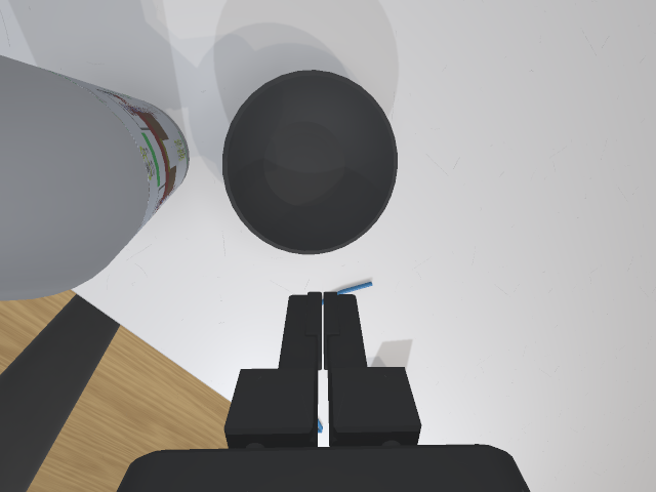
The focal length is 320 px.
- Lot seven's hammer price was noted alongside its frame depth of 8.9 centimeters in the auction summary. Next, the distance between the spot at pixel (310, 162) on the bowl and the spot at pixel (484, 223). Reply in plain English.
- The segment joining the spot at pixel (310, 162) on the bowl and the spot at pixel (484, 223) has a length of 19.1 centimeters.
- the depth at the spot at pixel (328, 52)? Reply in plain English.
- The z-distance from the camera to the spot at pixel (328, 52) is 23 centimeters.
